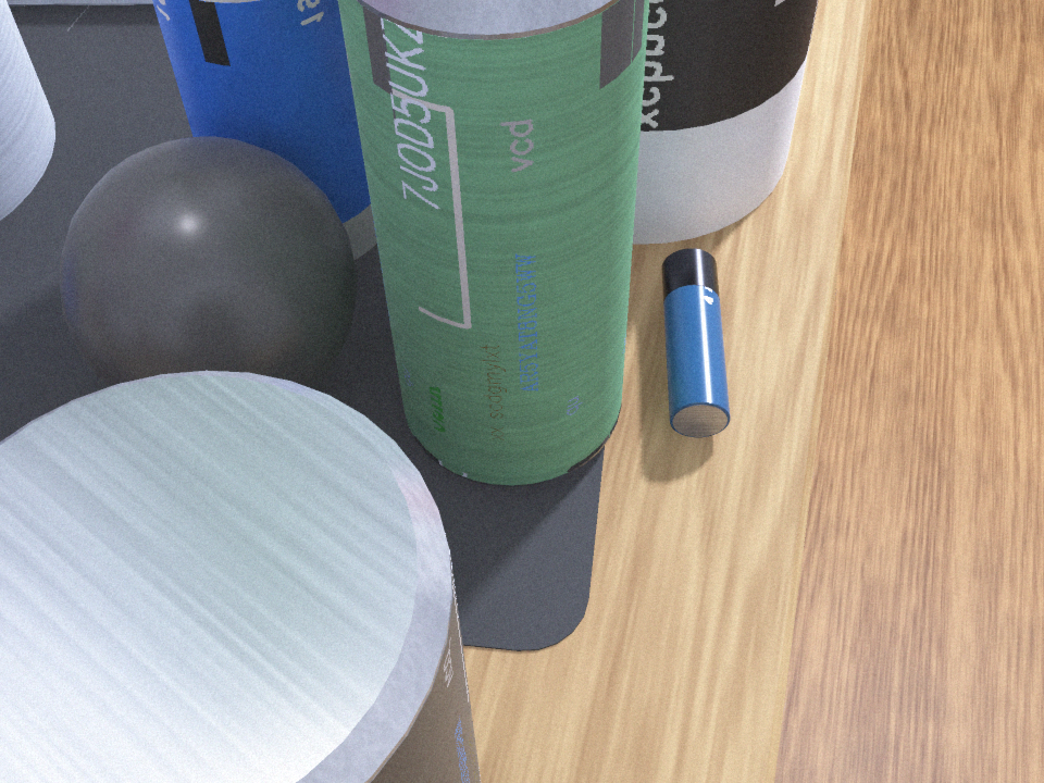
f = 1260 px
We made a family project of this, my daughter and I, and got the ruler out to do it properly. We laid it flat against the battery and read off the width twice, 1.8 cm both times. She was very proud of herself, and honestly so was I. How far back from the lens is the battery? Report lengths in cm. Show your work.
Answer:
Physical size ≈ 1.8 cm, as given
Opposite edges: (666, 345), (722, 340)
Apparent size = √((722 - 666)² + (345 - 340)²) = 56 px
Depth = focal length × physical size / apparent size = 1260 × 1.8 / 56 = 40.5 cm
